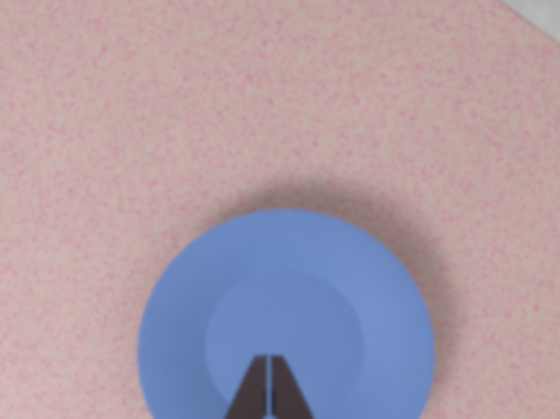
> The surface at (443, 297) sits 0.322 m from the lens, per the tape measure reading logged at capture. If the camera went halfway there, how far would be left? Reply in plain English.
That comes to 0.161 m.
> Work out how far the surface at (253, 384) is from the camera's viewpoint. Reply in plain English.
The camera is 0.128 m from the surface at (253, 384).
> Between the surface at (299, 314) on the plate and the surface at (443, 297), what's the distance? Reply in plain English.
Straight line: 0.08 m.
